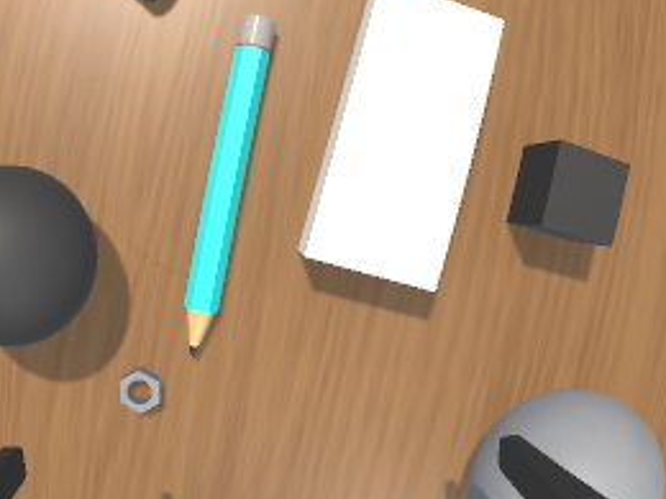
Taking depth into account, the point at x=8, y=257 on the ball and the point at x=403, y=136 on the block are 4.4 in apart.
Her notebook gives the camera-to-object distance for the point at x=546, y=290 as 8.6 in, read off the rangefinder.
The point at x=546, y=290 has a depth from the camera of 8.6 in.
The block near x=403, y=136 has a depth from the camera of 7.1 in.
